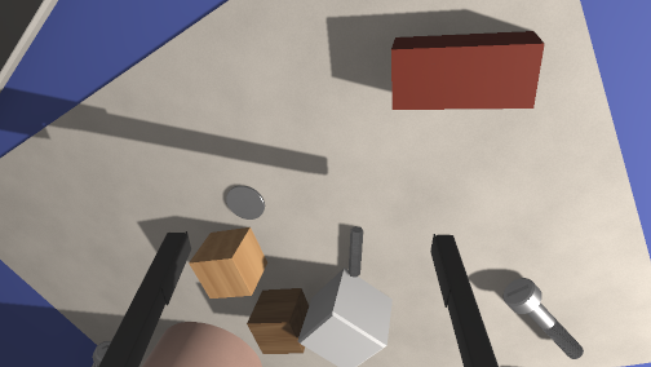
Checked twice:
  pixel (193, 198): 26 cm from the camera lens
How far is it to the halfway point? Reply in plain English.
That comes to 13 cm.
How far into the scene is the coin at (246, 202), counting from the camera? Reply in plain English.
25 cm.
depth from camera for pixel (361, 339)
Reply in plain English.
The camera is 23.7 cm from pixel (361, 339).
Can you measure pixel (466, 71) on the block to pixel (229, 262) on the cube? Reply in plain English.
I get 16 cm.
